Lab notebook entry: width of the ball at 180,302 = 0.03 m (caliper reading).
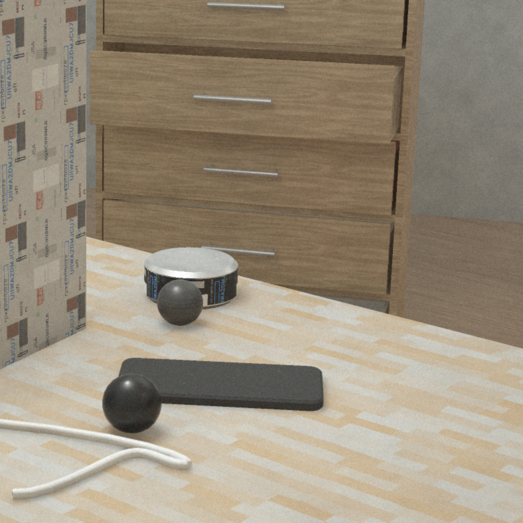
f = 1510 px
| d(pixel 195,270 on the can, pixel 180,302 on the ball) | 0.05 m. |
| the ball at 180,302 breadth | 0.03 m. |
